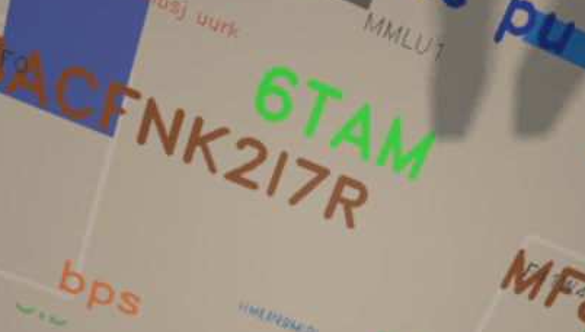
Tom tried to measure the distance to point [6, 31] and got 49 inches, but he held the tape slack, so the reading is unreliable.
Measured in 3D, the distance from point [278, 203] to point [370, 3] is 2.1 inches.
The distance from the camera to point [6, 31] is 7.2 inches.
